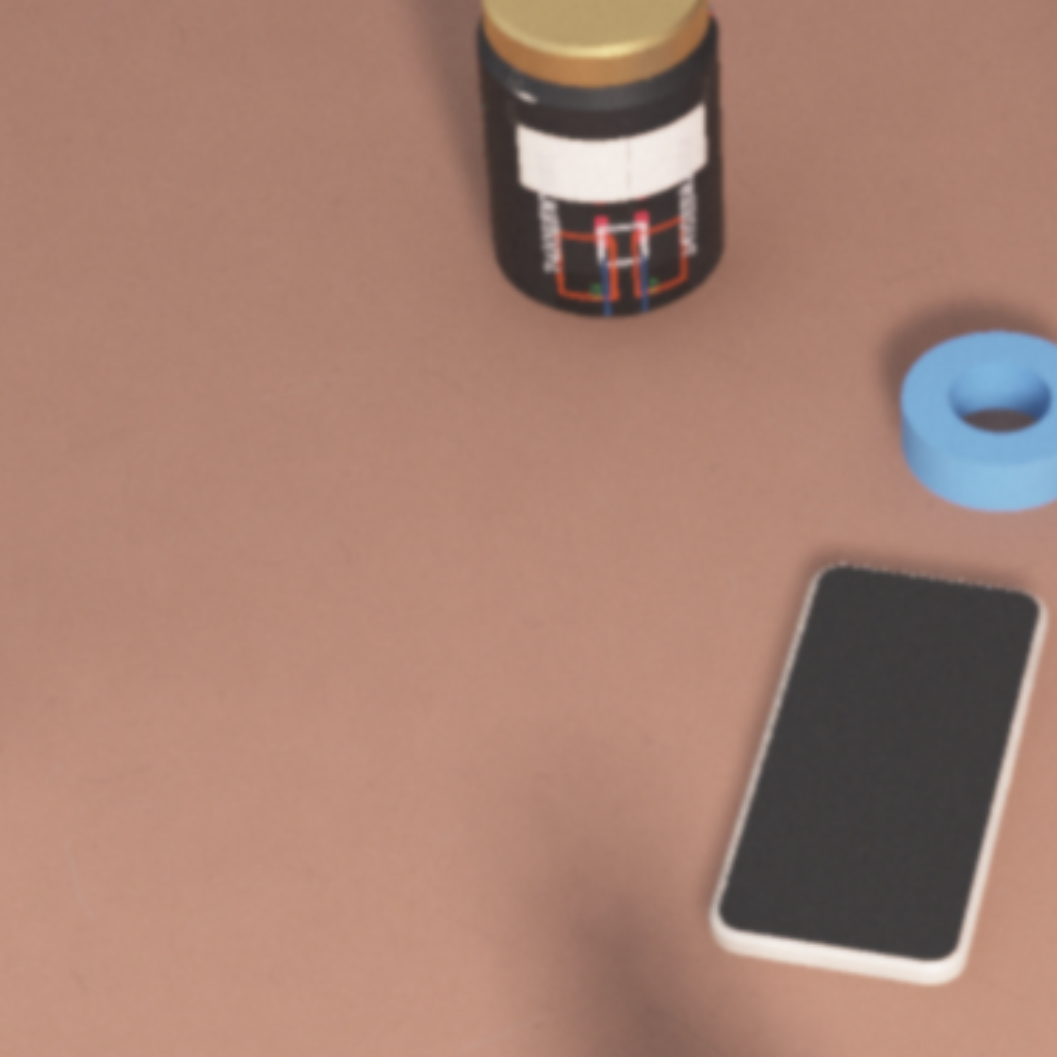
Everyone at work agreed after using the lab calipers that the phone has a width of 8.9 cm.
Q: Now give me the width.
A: 8.9 cm
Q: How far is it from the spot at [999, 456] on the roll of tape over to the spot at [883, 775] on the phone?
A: 15.6 cm
